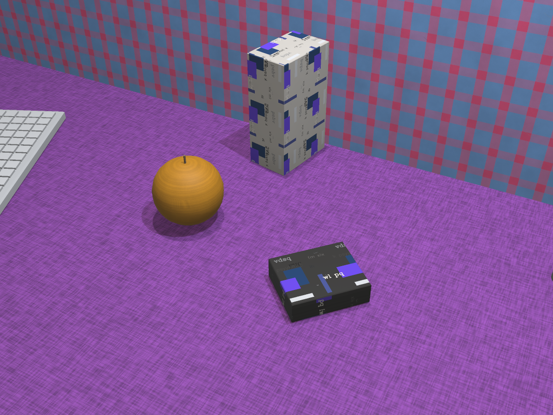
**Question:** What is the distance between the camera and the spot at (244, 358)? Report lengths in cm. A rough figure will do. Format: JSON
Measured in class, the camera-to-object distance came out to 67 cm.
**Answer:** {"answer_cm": 67}

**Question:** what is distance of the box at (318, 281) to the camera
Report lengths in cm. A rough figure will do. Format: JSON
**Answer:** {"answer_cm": 72}

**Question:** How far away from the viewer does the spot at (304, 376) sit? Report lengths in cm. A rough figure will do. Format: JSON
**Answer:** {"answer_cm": 65}

